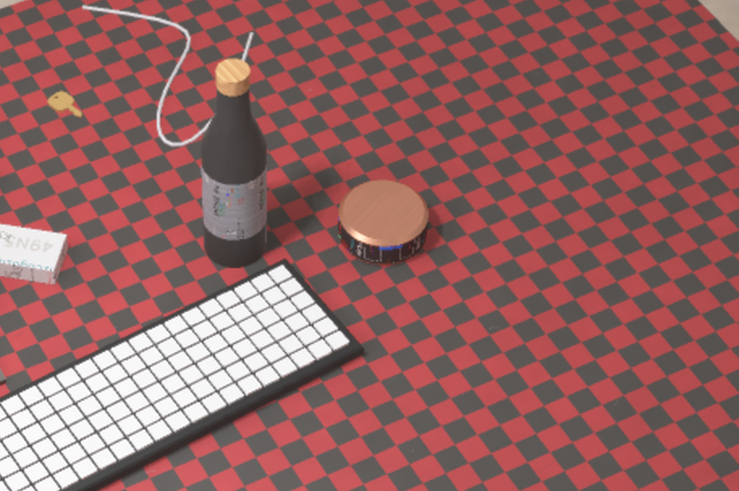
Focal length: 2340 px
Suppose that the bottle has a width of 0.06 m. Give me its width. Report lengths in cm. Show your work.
True size ≈ 6.0 cm (your figure)
There's nothing to calculate: the width is 6.0 cm.
